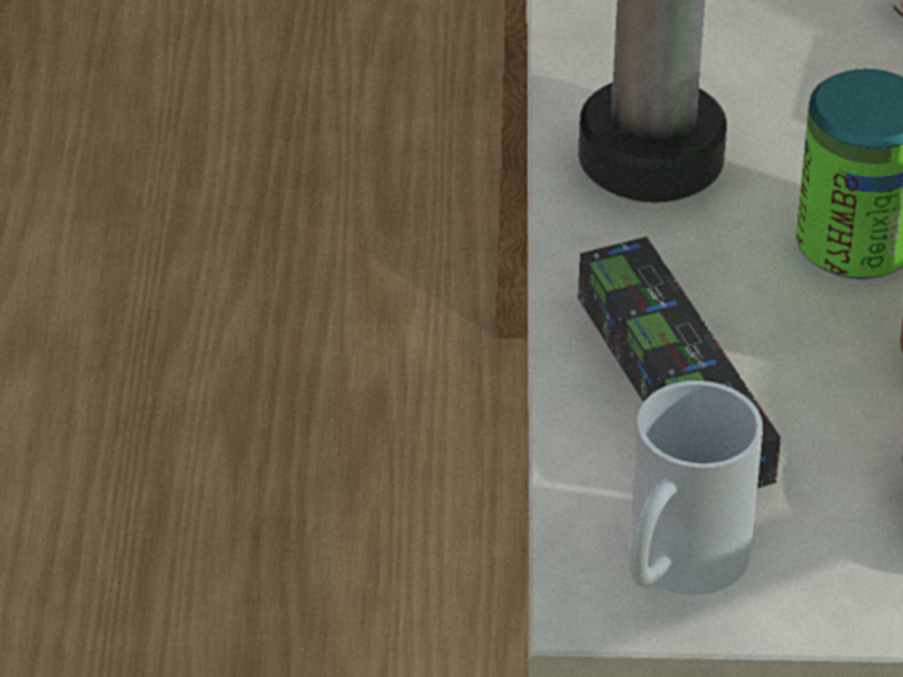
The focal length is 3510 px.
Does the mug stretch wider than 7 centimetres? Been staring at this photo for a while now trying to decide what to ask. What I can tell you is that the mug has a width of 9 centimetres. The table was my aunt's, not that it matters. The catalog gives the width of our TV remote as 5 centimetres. Yes.
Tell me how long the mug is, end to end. ~16 centimetres.
